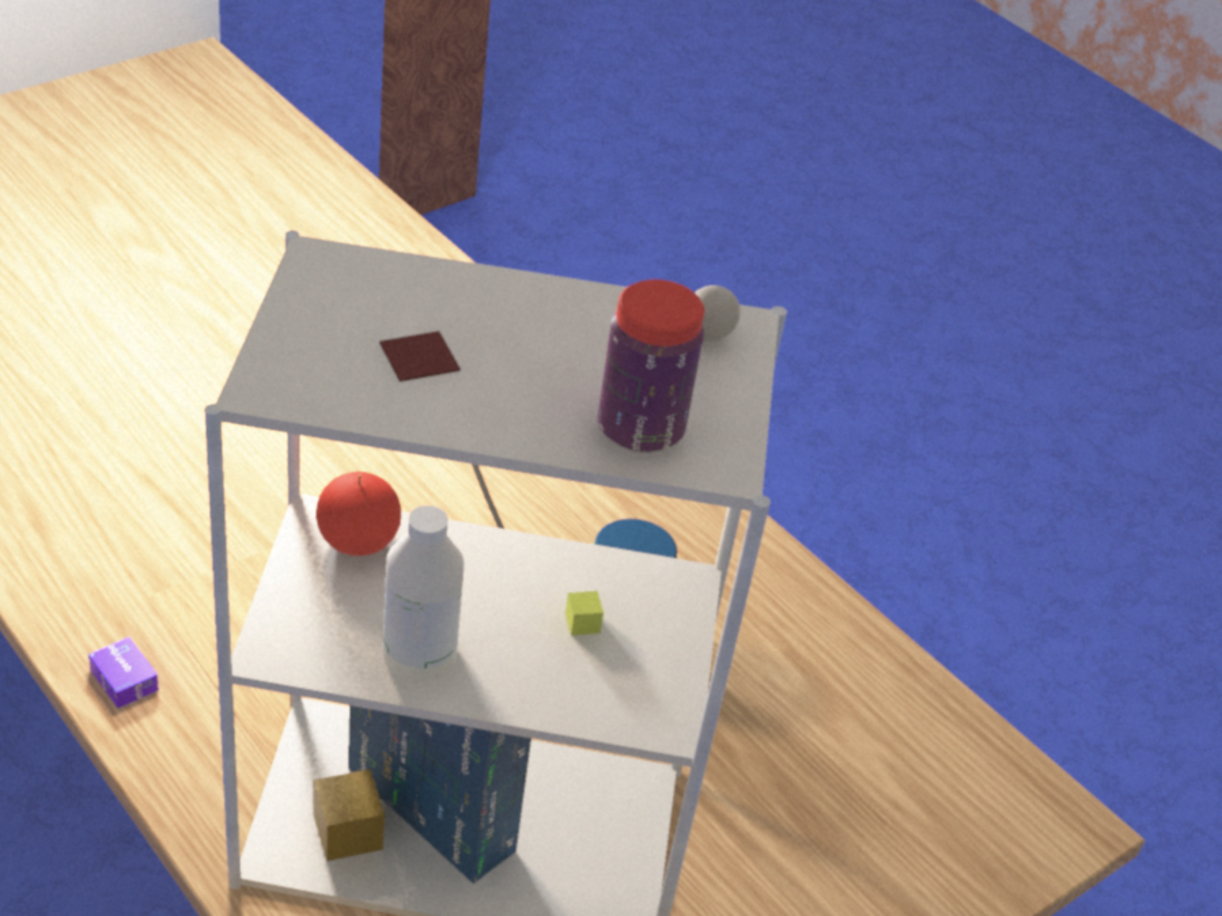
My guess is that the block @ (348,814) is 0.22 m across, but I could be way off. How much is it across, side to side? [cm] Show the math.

Depth ≈ 159.2 cm
Endpoints: (316, 821), (383, 807)
Span in pixels = √((383 − 316)² + (821 − 807)²) = 68 px
Focal length ≈ 1790 px
Physical span = depth × span in pixels / focal length = 159.2 × 68 / 1790 = 6.0 cm
